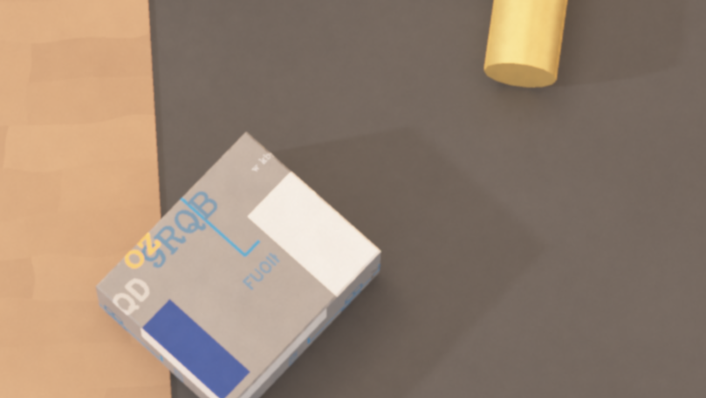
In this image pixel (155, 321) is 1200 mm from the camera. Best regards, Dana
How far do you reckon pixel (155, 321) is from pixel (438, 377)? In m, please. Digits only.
0.09
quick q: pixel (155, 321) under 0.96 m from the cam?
no
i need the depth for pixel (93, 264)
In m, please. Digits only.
1.23
